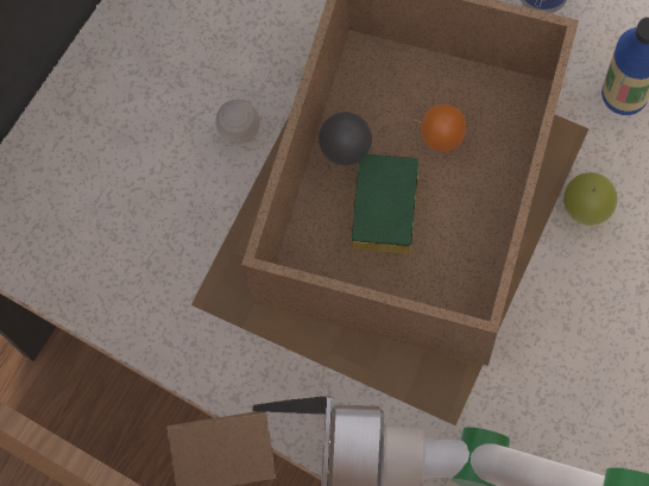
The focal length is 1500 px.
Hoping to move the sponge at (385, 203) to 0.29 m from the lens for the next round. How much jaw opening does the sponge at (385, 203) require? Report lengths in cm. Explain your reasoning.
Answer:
Distance from the camera ≈ 186.1 cm
Edges: (355, 201), (413, 206)
Size in the image = √((413 - 355)² + (206 - 201)²) = 58 px
Physical size = distance from the camera × size in the image / focal length = 186.1 × 58 / 1500 = 7.2 cm
